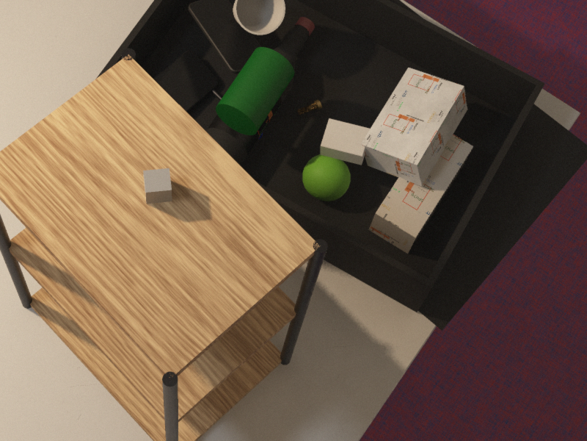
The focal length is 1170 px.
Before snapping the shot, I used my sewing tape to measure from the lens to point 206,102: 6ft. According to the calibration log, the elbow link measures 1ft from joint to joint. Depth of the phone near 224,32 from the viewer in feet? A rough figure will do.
6

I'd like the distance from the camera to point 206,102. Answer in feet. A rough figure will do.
6

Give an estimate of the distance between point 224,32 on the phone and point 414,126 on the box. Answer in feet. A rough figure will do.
1

